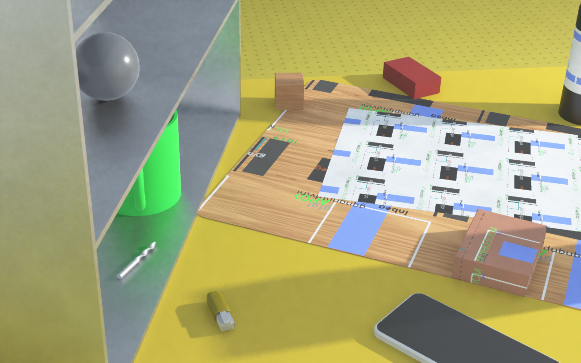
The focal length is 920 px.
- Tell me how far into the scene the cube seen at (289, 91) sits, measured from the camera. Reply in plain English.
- Approximately 1118 mm.
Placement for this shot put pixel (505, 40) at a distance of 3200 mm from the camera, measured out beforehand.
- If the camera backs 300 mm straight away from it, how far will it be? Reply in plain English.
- Going by the figure you gave, it's 3500 mm.
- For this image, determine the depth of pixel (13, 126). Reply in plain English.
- Depth: 554 mm.
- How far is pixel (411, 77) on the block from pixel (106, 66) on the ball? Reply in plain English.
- I get 494 mm.
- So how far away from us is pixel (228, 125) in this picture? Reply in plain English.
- That's 1049 mm.
